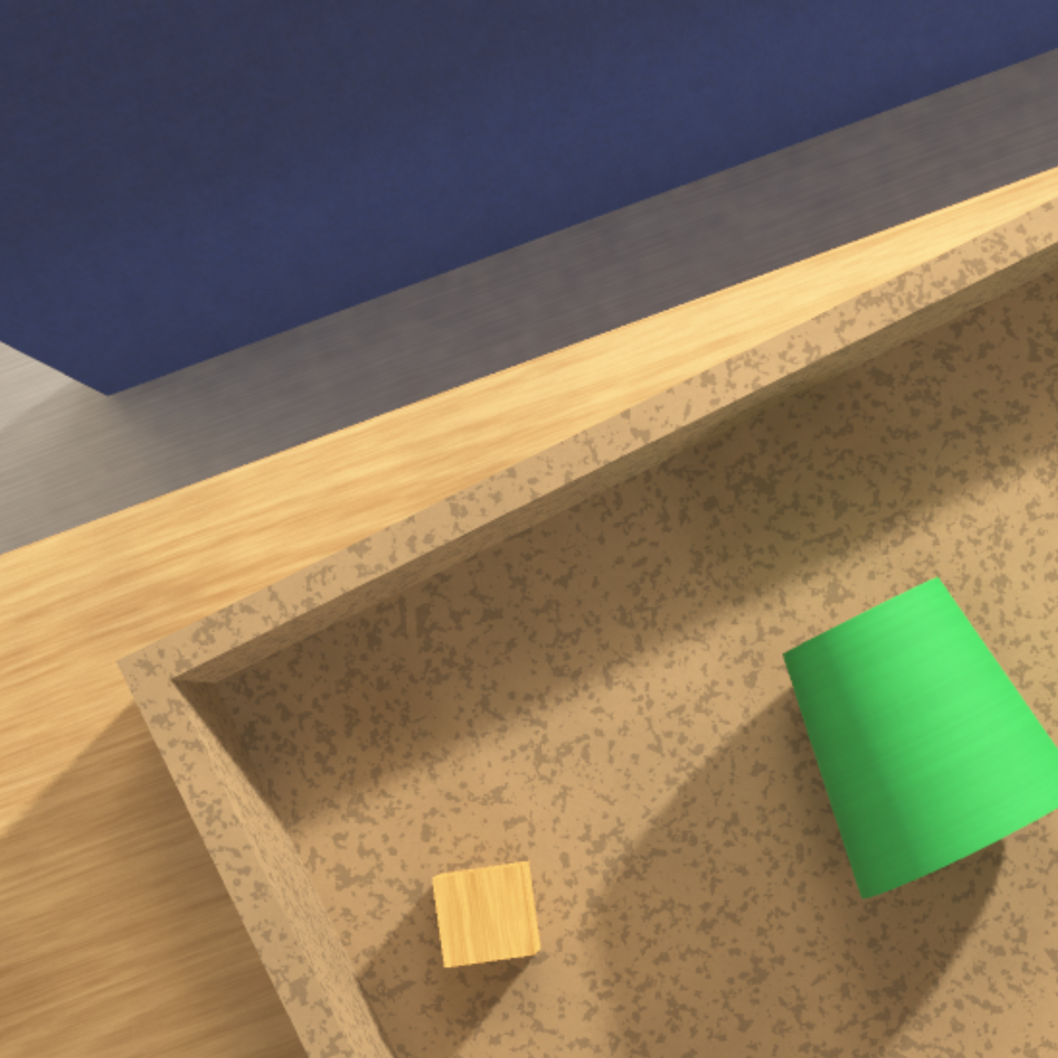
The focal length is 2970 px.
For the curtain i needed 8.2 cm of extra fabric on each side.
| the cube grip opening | 3 cm. |
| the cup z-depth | 87 cm. |
